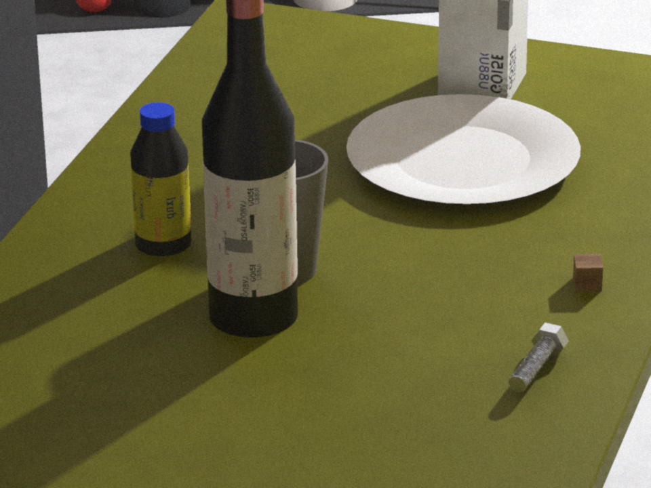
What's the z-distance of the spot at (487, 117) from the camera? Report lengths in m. 2.55 metres
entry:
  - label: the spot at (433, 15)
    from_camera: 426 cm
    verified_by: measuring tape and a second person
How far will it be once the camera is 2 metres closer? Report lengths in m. 2.26 metres
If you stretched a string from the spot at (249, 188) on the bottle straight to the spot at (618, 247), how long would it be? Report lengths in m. 0.38 metres
